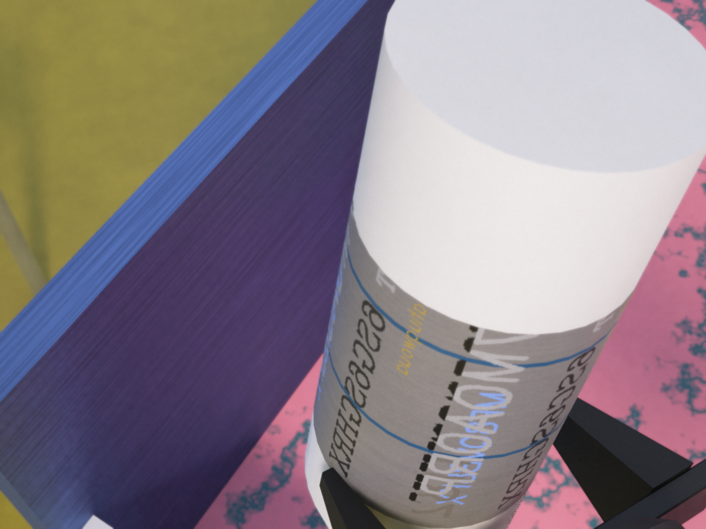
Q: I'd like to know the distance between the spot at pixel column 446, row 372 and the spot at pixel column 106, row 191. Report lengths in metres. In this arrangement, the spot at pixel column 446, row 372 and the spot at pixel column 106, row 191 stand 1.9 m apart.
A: 1.9 m
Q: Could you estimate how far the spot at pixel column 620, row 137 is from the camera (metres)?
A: about 0.186 m
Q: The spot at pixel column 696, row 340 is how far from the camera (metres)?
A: about 0.791 m
